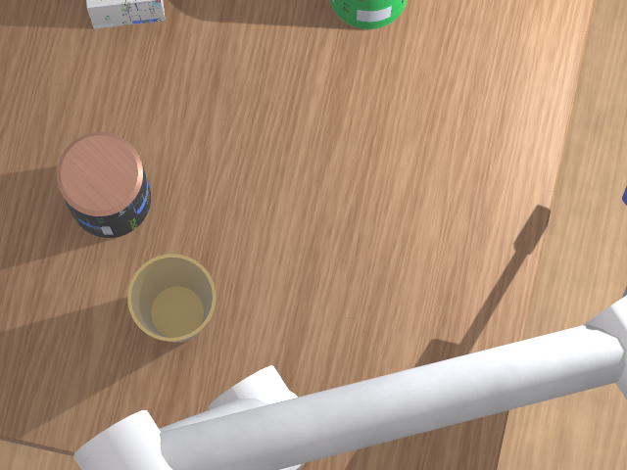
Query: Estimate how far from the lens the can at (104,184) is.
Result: 1.97 m
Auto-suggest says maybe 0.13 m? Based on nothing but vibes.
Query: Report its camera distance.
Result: 1.97 m
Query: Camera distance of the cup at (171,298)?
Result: 2.06 m
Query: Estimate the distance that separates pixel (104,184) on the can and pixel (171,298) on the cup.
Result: 0.14 m
